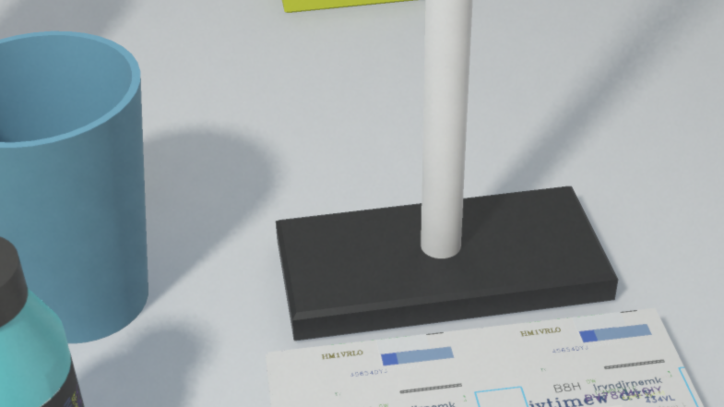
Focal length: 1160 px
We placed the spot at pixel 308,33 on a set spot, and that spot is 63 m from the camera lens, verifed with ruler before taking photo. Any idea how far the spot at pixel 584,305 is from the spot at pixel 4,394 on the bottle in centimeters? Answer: 23 centimeters
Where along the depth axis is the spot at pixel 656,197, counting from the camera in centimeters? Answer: 51.1 centimeters
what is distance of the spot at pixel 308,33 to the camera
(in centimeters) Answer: I think there's been a mix-up: it looks like 62.9 centimeters, not 63 m.
